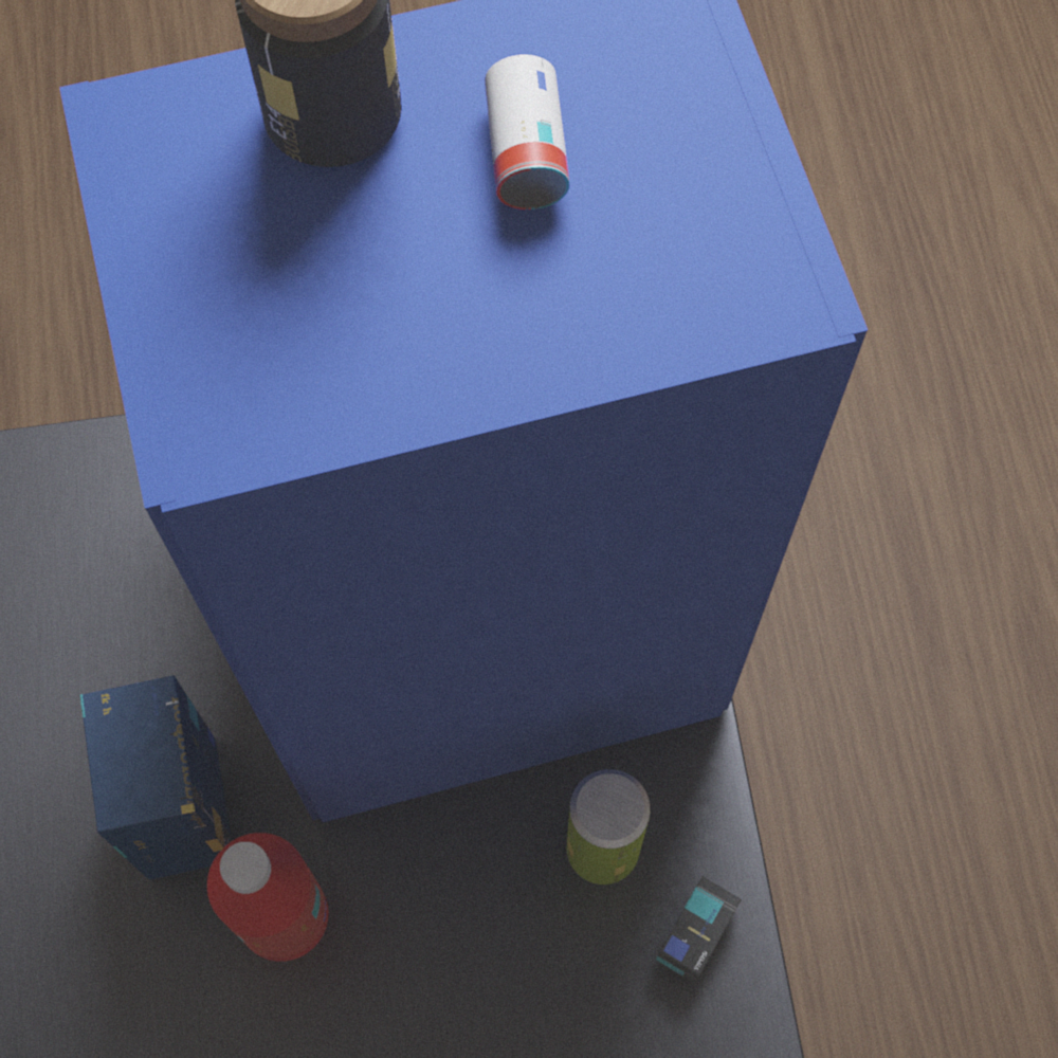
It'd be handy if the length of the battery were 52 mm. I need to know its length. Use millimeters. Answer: 68
